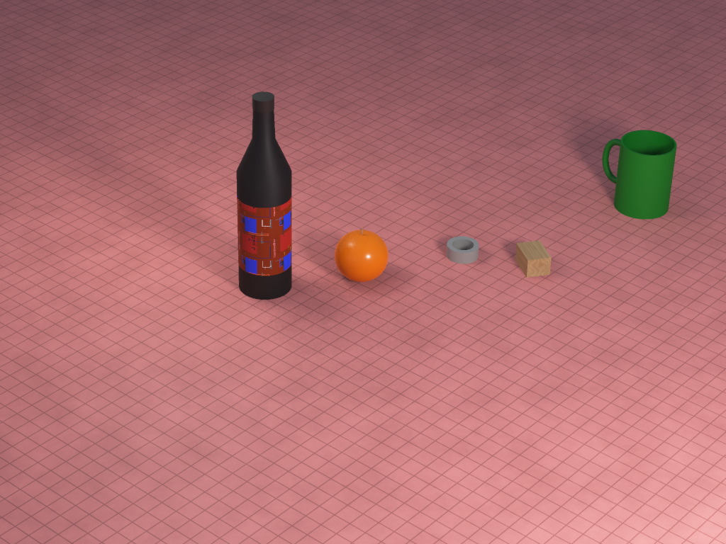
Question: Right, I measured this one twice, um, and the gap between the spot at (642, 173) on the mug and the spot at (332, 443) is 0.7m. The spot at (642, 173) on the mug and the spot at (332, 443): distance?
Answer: Based on your figure, 0.7m.

